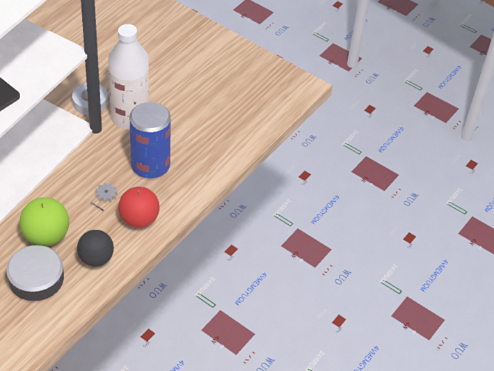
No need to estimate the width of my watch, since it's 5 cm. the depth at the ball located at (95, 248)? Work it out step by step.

Actual size ≈ 5.5 cm
Opposite edges: (77, 248), (113, 248)
Size in pixels = 113 − 77 = 36 px
Focal length ≈ 1050 px
Distance = focal length × actual size / size in pixels = 1050 × 5.5 / 36 = 160.4 cm
